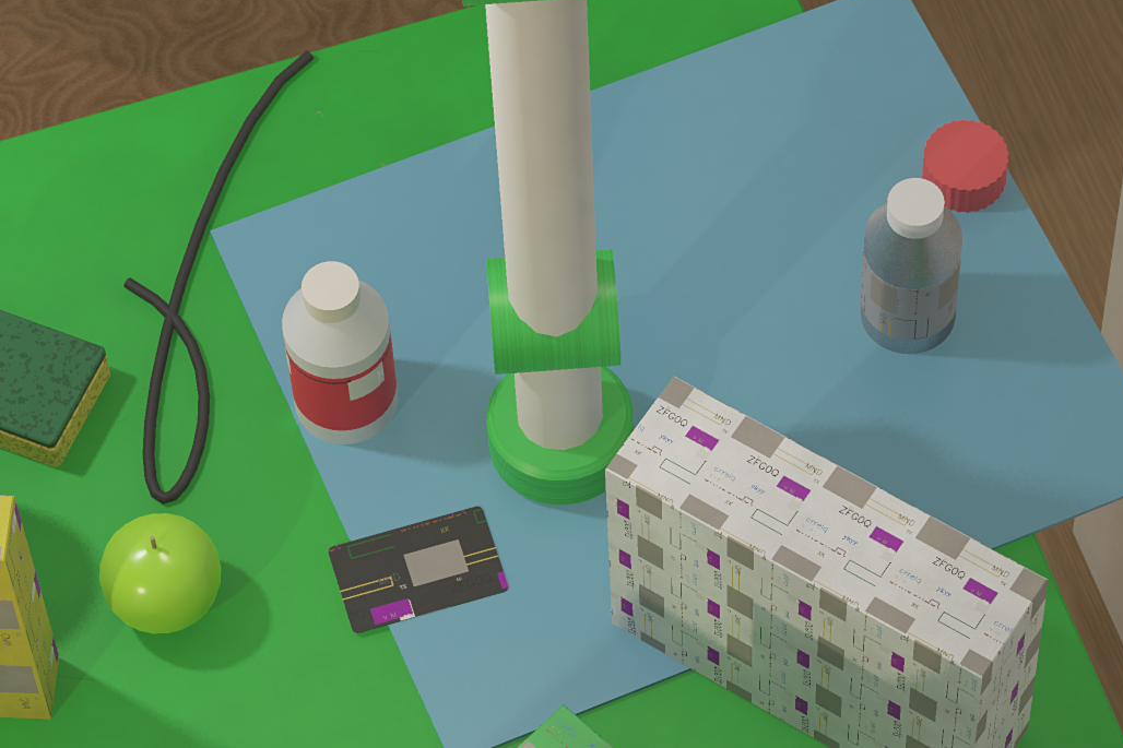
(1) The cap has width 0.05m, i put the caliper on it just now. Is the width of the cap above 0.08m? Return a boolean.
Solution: false
